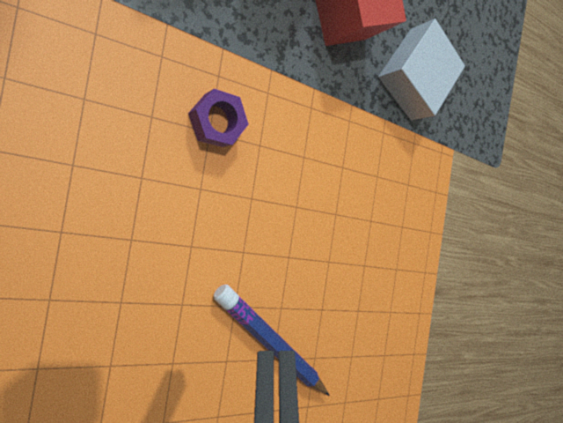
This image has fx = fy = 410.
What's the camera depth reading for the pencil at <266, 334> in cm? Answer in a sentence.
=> The camera is 23.6 cm from the pencil at <266, 334>.
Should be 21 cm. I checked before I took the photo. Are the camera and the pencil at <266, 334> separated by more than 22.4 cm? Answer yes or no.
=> No
